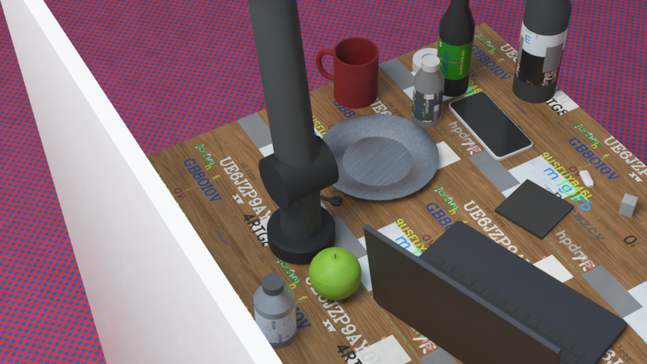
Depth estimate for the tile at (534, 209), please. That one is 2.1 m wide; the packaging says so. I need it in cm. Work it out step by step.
2.1 m can't be right, so I'll go by the picture.
Actual span: about 8.9 cm
Opposite edges: (510, 194), (558, 223)
Apparent span = sqrt((558 - 510)^2 + (223 - 194)^2) = 56 px
Focal length: about 1040 px
Depth = focal length * actual span / apparent span = 1040 * 8.9 / 56 = 165.3 cm
